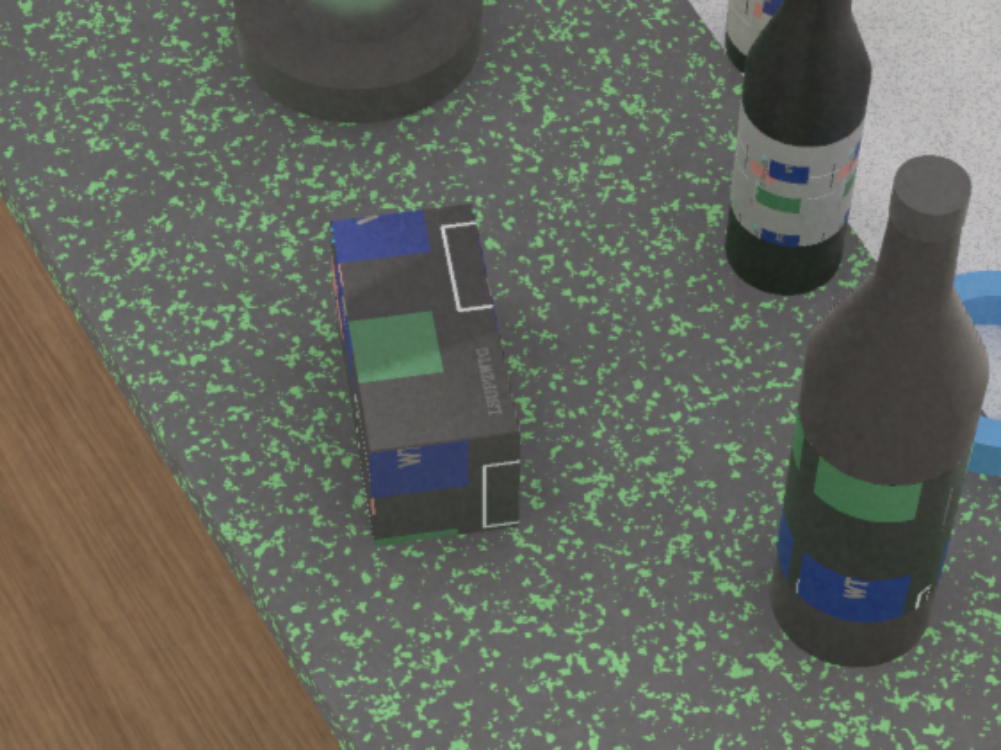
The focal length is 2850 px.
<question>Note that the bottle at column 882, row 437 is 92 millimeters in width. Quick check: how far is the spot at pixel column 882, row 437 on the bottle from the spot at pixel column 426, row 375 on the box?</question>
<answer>303 millimeters.</answer>
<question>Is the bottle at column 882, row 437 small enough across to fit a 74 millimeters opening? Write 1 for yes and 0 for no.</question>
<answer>0</answer>
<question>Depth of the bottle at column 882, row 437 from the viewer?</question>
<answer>1468 millimeters.</answer>
